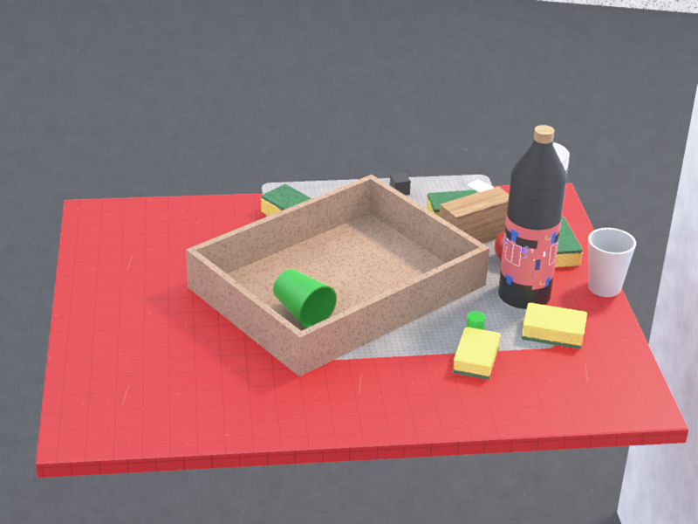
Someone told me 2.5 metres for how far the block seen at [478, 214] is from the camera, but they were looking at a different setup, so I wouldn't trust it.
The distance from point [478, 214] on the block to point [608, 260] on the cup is 0.25 metres.
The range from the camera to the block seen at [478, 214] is 2.41 metres.
